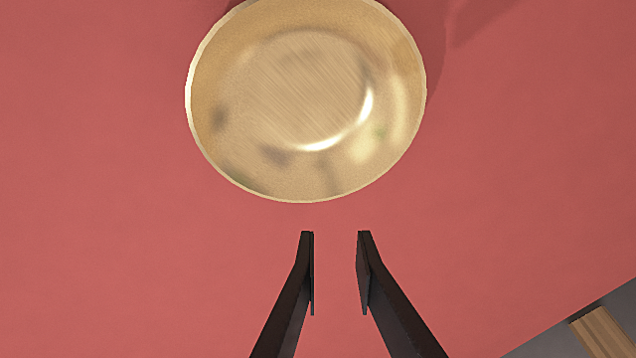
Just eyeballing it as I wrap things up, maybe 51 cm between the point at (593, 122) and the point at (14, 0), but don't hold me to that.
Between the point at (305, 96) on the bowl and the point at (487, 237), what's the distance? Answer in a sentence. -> It's about 30.4 cm.
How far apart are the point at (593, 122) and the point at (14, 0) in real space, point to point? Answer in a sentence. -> That's roughly 45.3 cm.
